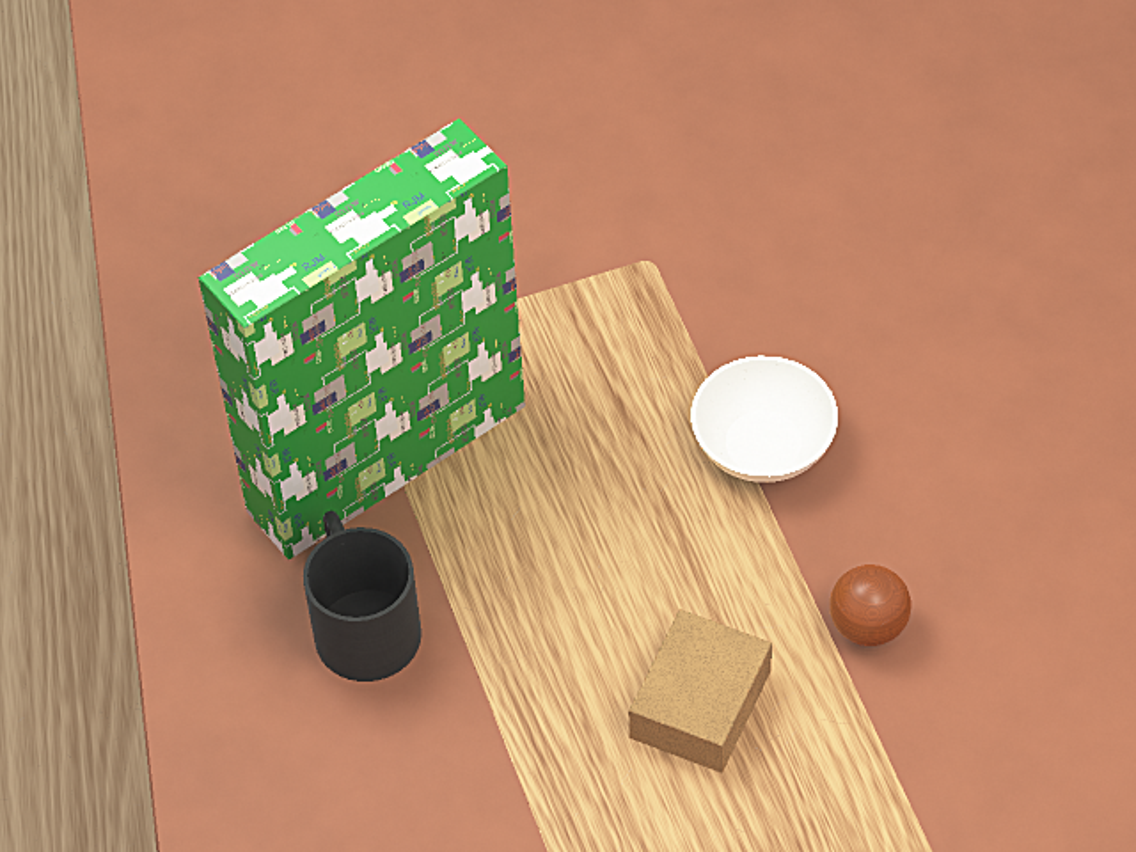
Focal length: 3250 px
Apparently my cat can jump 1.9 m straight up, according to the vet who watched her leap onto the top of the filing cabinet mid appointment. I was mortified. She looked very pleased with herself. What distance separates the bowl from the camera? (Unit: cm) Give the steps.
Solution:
Actual size ~ 10.5 cm
Endpoints: (691, 419), (836, 419)
Size in the image = 836 - 691 = 145 px
Distance from the camera = focal length * actual size / size in the image = 3250 * 10.5 / 145 = 235.3 cm
